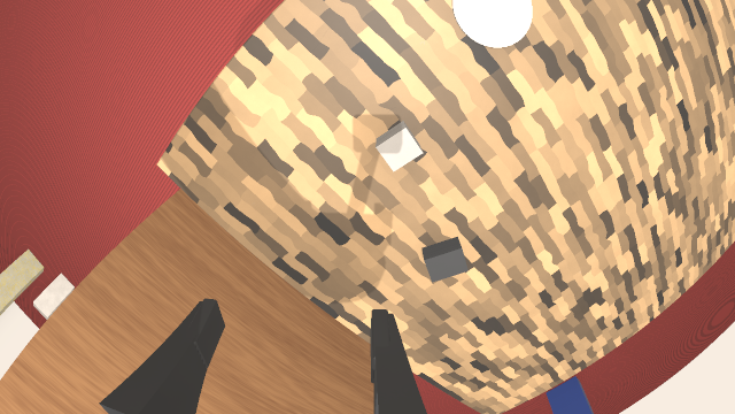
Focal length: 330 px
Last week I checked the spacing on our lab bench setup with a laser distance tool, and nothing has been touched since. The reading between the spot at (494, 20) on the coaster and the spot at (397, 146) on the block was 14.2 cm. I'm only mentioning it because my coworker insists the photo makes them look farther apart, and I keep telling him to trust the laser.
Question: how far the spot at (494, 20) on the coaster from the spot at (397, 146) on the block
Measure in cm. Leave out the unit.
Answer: 14.2

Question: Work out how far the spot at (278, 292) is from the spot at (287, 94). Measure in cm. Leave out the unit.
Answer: 50.5

